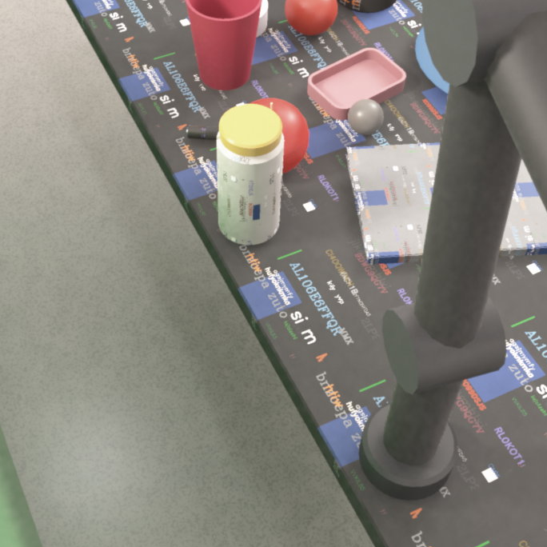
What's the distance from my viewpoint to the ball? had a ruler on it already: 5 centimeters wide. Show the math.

Physical size ≈ 5.0 cm (from the question)
Endpoints: (348, 117), (383, 117)
Size in pixels = 383 − 348 = 35 px
Focal length ≈ 940 px
Distance = focal length × physical size / size in pixels = 940 × 5.0 / 35 = 134.3 cm
